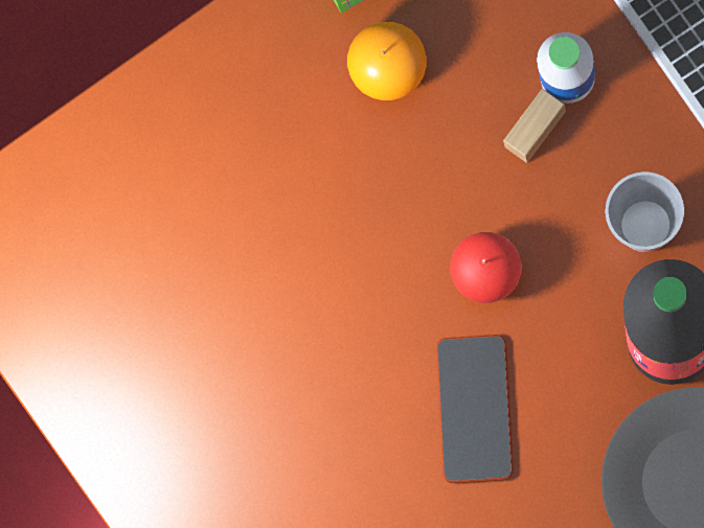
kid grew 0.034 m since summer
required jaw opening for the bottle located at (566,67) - 0.05 m.
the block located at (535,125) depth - 3.87 m.
